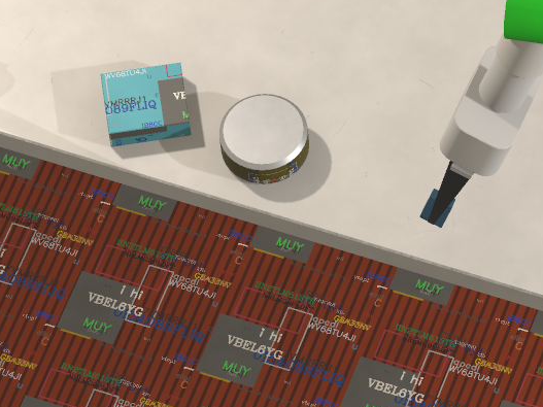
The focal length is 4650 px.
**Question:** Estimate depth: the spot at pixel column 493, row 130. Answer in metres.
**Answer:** Roughly 4.13 m from the viewpoint.

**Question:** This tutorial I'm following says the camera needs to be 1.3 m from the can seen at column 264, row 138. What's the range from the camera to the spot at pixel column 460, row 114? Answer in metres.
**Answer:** Somewhere near 4.13 m.

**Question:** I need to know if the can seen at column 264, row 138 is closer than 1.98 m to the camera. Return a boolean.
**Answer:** false

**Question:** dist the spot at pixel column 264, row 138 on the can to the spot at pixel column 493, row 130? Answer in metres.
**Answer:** About 0.39 m, straight-line.

